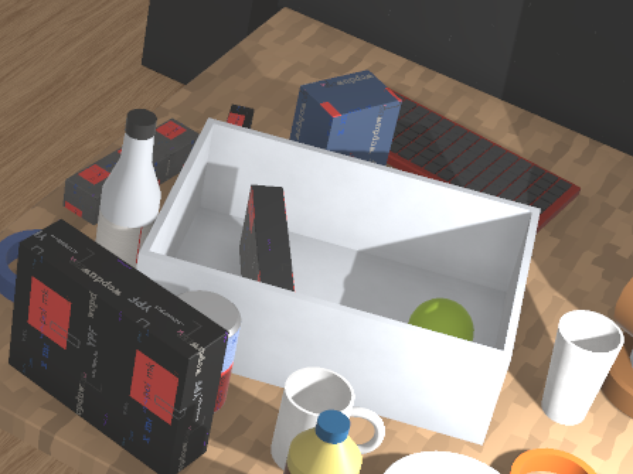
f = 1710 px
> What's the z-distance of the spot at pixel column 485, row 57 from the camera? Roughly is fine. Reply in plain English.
The camera sees the spot at pixel column 485, row 57 at a depth of 2.2m.
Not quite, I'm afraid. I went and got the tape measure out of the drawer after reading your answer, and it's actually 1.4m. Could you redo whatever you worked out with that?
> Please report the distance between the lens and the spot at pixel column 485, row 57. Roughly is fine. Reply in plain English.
Measured from the camera, the spot at pixel column 485, row 57 is 1.4m away.
